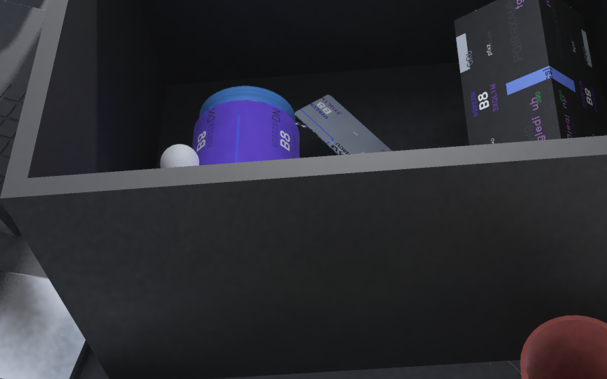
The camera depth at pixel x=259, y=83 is 85 centimetres.
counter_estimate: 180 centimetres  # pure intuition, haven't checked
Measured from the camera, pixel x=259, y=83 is 85 centimetres away.
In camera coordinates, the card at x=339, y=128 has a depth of 77 centimetres.
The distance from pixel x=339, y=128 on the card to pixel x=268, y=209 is 25 centimetres.
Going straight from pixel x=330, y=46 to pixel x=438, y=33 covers 9 centimetres.
